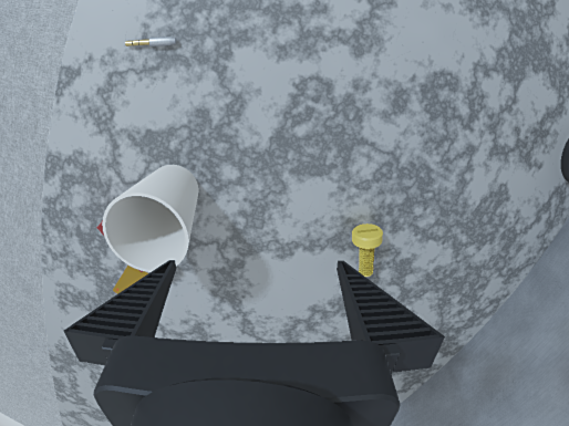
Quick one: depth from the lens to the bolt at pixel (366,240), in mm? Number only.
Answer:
386
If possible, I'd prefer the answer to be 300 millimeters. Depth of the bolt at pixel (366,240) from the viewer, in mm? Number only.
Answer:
386
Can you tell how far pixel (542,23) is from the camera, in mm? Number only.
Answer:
290
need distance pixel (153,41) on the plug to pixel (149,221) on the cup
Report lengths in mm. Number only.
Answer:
202
